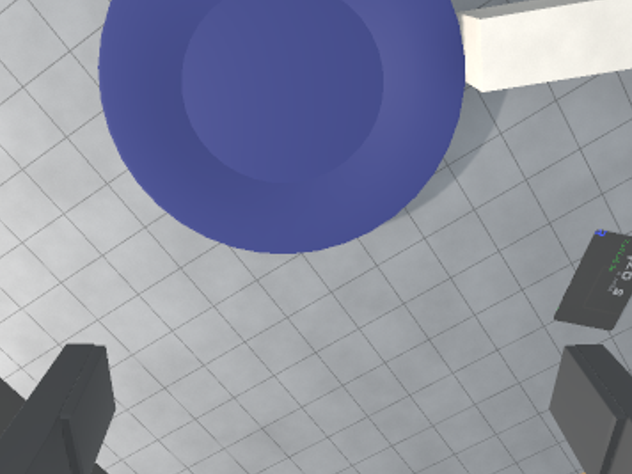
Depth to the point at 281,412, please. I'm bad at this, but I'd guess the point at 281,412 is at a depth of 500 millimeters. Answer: ~503 millimeters.
